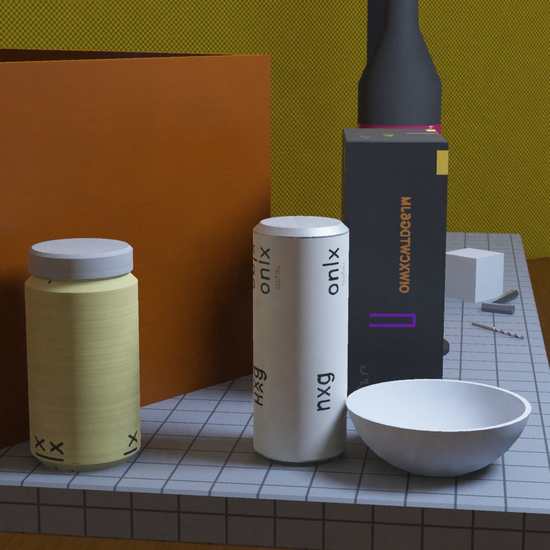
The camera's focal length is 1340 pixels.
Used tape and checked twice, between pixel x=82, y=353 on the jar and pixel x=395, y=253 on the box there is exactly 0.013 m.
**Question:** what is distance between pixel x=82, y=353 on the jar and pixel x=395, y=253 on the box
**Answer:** About 0.217 m, going by the photo. Is 0.013 m a typo?

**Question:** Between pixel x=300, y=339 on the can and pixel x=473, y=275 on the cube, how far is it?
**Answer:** 0.47 m.

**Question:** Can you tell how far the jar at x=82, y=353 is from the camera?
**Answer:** 0.715 m.

